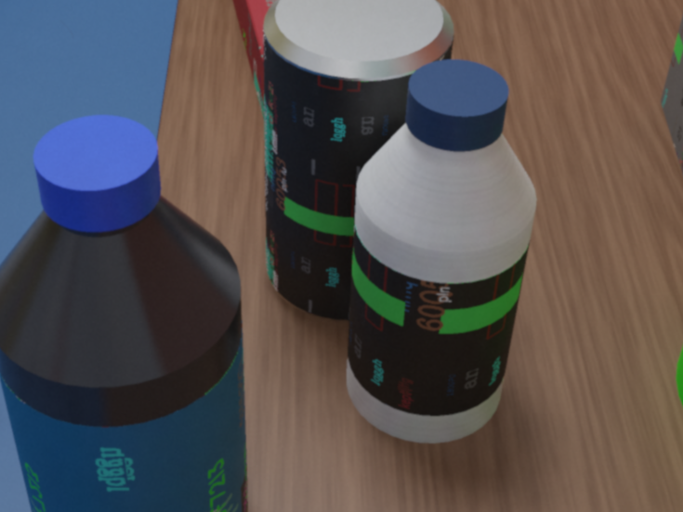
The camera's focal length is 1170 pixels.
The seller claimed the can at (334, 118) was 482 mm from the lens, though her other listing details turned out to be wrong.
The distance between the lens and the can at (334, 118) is 392 mm.
